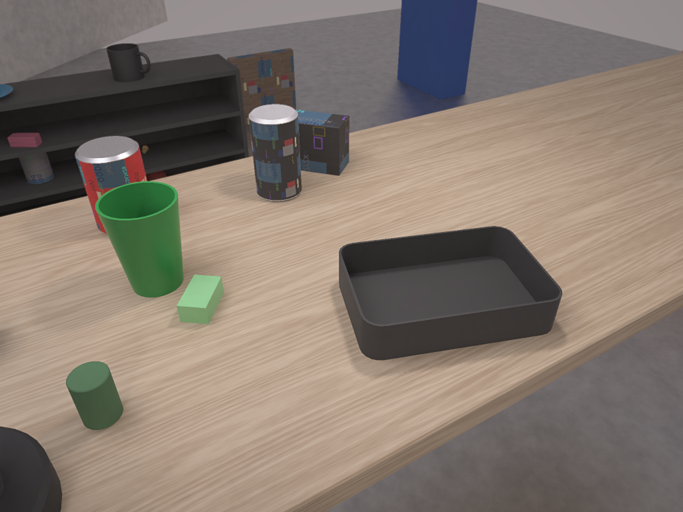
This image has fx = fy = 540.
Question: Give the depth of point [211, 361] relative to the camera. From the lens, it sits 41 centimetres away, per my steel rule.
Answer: The depth is 41 centimetres.

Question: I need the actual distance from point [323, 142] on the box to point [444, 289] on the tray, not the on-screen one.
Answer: I get 25.8 centimetres.

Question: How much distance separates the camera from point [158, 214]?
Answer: 42.3 centimetres.

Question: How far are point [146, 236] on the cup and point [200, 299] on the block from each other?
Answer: 6.6 centimetres

